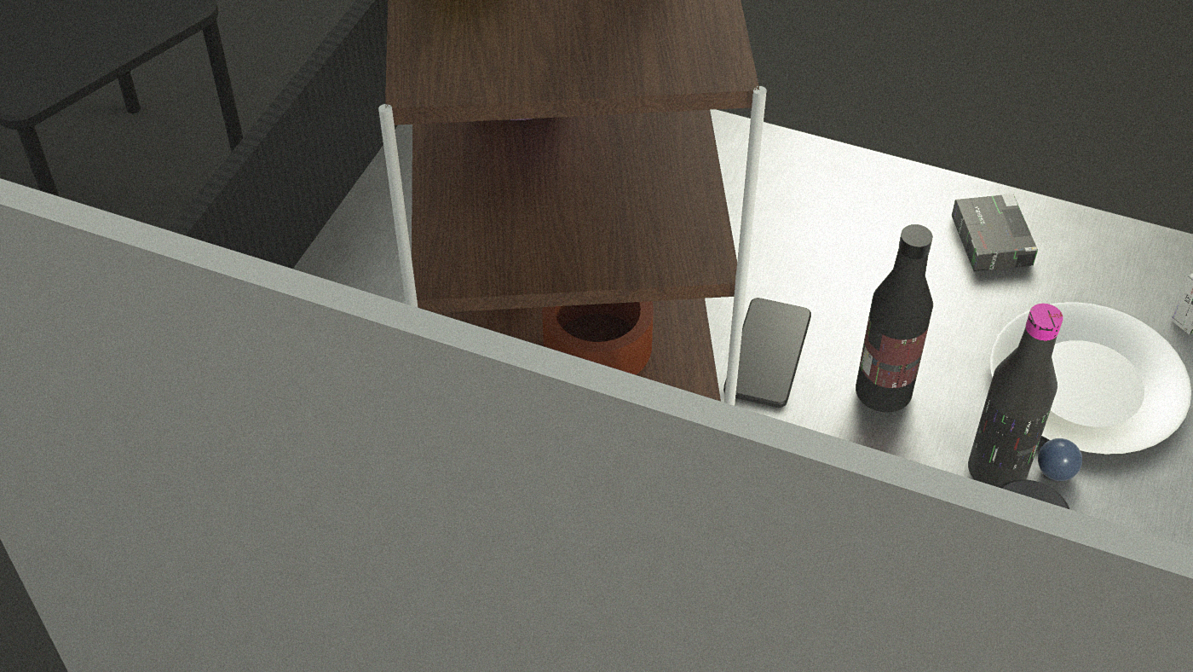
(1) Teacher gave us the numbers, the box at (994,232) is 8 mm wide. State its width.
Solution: That 8 mm doesn't fit this picture. I'd estimate 8 cm.
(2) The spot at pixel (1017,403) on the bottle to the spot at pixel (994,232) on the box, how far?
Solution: ~36 cm
